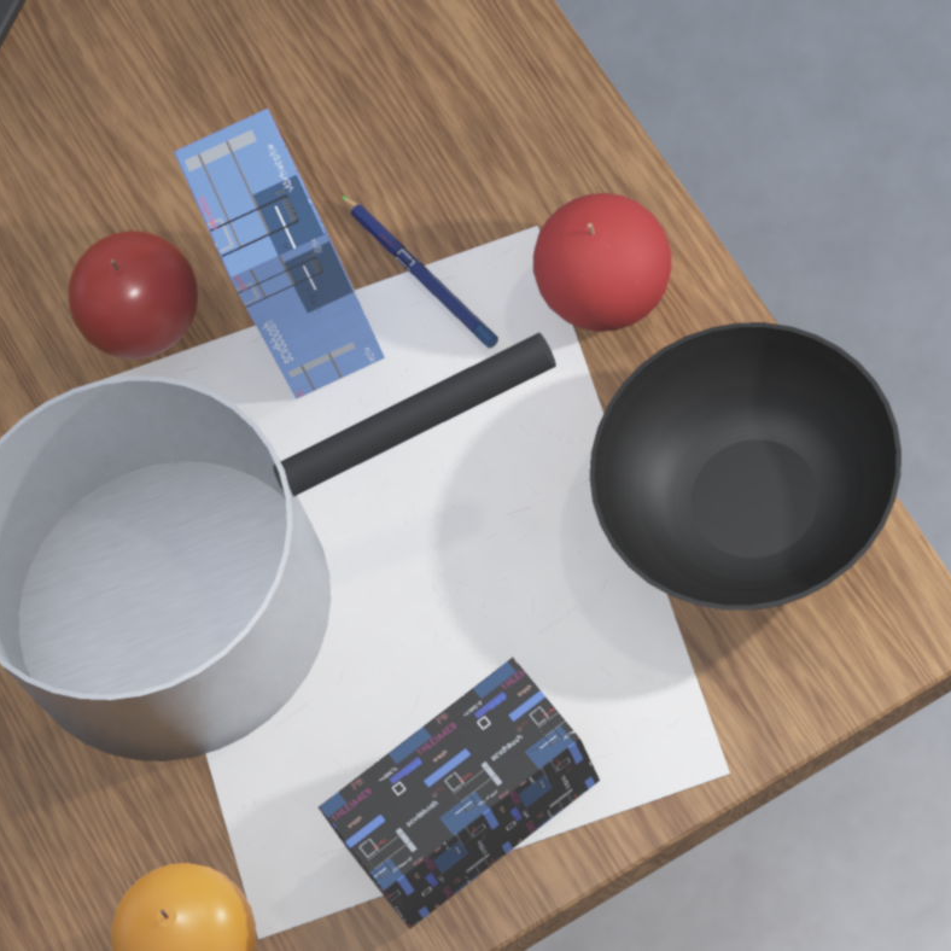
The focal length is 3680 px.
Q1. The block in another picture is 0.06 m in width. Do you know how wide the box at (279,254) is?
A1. 0.06 m

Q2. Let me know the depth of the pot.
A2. 2.21 m

